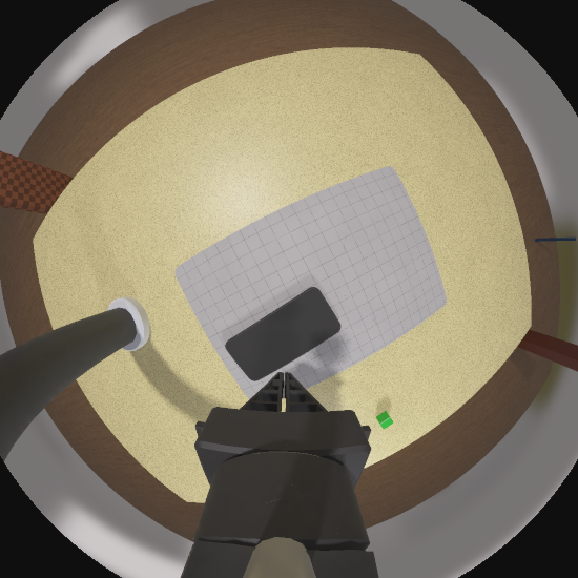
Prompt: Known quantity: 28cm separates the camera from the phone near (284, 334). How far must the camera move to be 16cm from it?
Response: Going by the figure you gave, it's 12cm.

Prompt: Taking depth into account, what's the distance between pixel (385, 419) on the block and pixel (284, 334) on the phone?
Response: It comes to 24.7cm.

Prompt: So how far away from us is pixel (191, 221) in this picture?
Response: That's 26.6cm.

